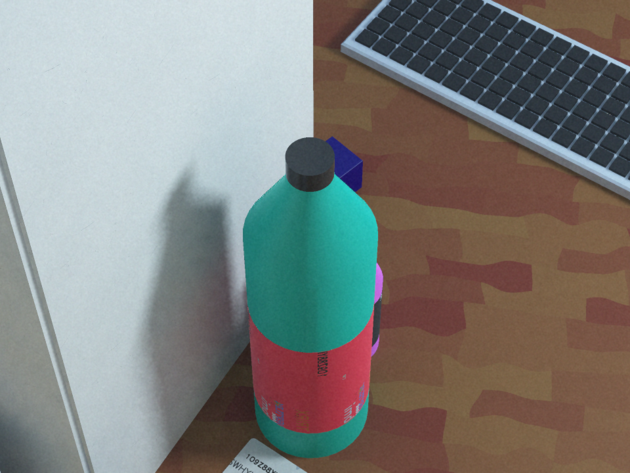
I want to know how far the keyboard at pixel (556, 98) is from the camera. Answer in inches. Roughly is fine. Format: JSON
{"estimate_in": 50}

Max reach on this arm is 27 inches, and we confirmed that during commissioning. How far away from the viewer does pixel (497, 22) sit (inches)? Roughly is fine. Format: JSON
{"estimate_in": 53}

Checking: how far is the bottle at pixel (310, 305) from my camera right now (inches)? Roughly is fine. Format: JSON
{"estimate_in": 36}

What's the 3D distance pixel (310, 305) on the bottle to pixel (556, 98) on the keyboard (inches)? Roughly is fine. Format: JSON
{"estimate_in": 18}

